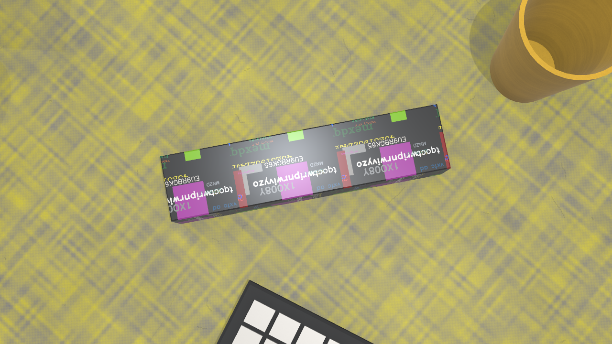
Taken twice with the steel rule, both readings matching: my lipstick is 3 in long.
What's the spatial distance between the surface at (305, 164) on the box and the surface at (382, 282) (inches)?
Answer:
Roughly 4 in.
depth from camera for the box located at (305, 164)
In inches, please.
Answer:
Roughly 19.6 in.
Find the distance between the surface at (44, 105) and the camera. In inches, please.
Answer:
Roughly 21.3 in.
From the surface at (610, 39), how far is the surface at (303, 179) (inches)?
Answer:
Roughly 8.2 in.
